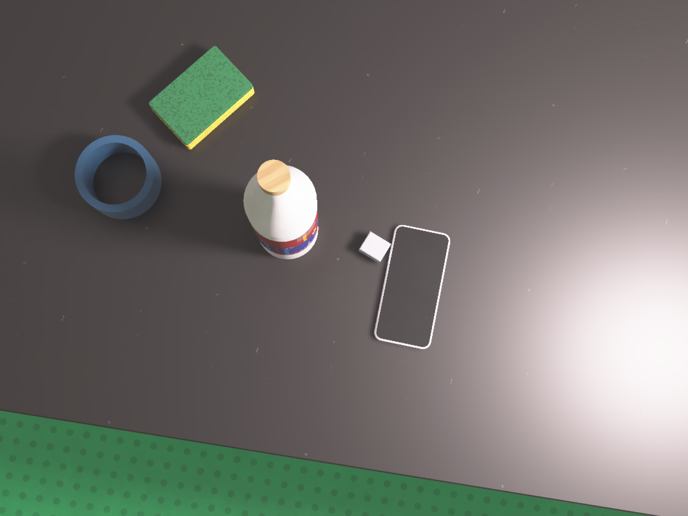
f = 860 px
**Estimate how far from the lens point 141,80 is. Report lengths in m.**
That's 1.102 m.

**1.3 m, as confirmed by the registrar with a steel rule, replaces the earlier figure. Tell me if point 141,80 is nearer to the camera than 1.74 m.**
Yes.

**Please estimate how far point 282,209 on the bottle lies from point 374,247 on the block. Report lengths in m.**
It comes to 0.275 m.

